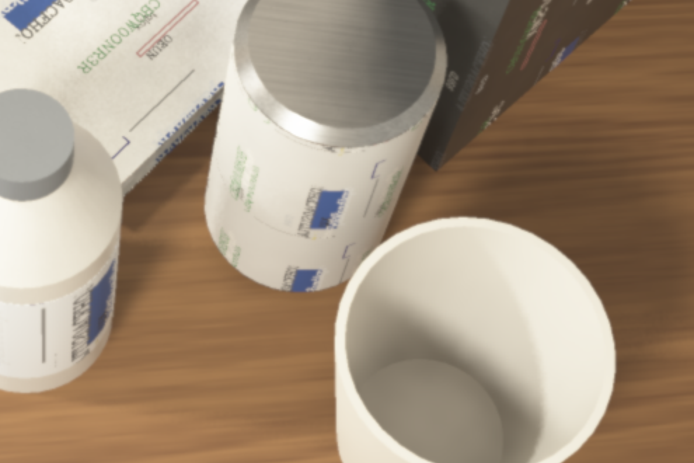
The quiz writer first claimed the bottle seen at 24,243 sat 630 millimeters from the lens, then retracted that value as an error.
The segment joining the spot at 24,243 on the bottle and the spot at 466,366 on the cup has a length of 182 millimeters.
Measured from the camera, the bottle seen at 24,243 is 551 millimeters away.
